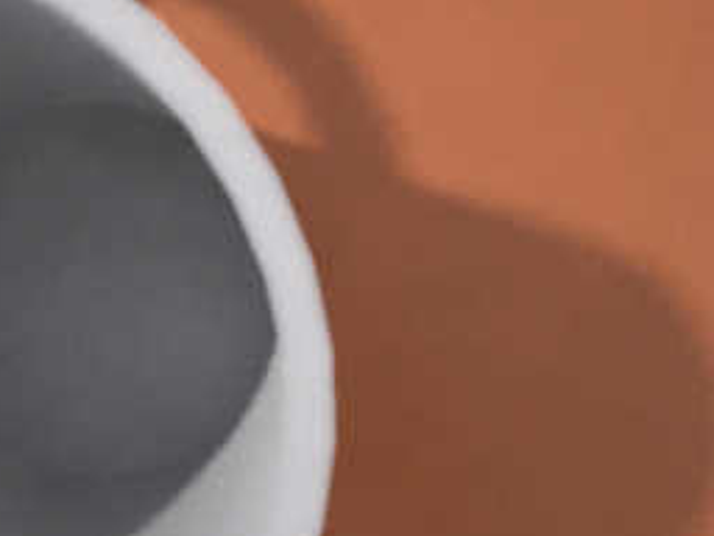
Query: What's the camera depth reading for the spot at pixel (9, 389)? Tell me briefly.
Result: The camera sees the spot at pixel (9, 389) at a depth of 134 mm.
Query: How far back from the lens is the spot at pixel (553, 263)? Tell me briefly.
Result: The camera sees the spot at pixel (553, 263) at a depth of 145 mm.
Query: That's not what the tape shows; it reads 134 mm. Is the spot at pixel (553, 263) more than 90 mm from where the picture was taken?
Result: Yep.
